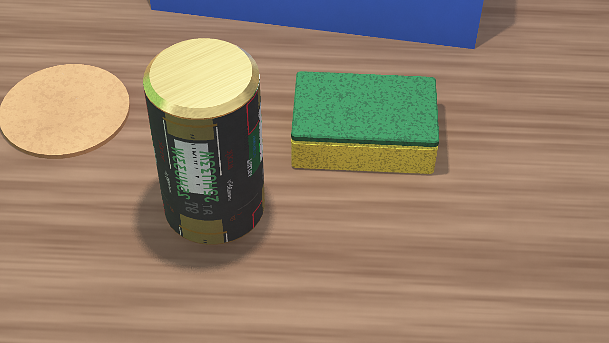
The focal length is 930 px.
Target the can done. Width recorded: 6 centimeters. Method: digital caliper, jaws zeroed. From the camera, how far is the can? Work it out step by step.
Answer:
Real span ~ 6.0 cm (as stated)
Edges: (152, 143), (261, 139)
Span in pixels = sqrt((261 - 152)**2 + (143 - 139)**2) = 109 px
Depth = focal length * real span / span in pixels = 930 * 6.0 / 109 = 51.2 cm
